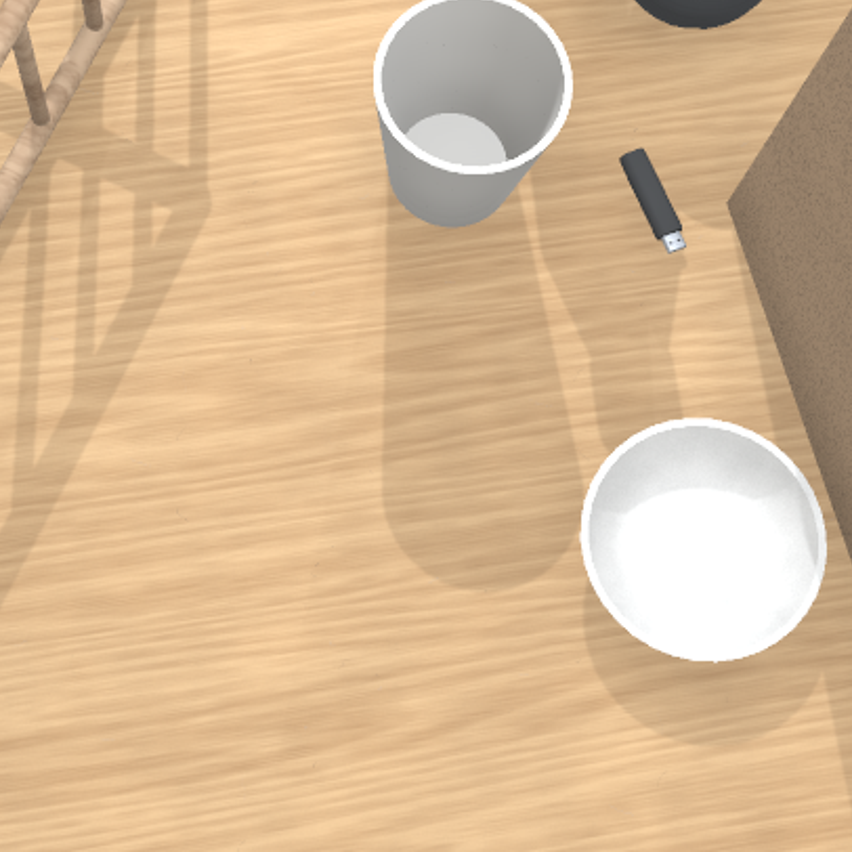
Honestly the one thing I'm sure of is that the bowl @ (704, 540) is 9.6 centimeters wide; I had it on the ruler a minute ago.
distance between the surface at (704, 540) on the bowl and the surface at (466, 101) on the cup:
20.7 centimeters
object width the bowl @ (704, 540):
9.6 centimeters
